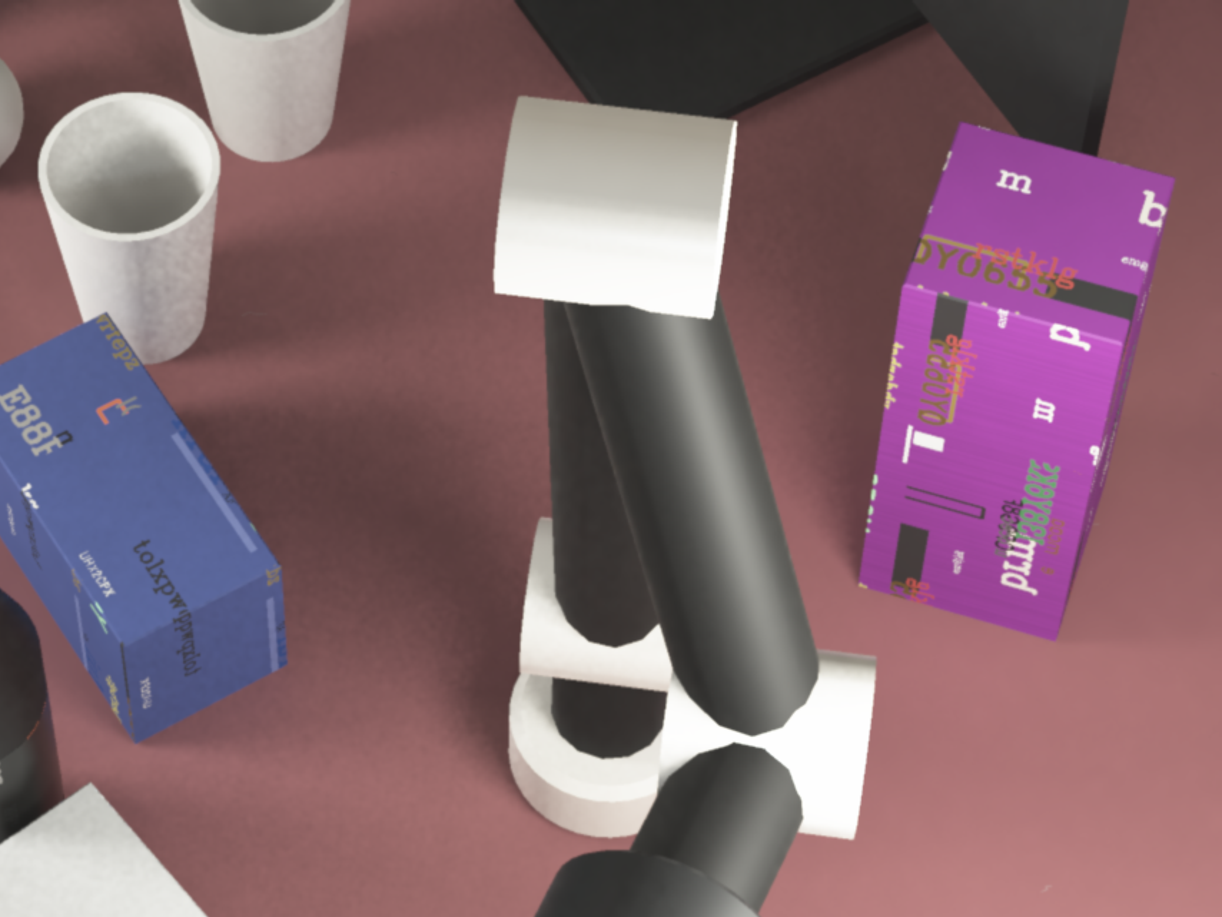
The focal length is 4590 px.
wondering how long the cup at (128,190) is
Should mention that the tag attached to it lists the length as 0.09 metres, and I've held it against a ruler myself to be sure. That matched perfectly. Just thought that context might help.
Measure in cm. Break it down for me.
Physical size ≈ 9.0 cm, as given
Answer: 9.0 cm
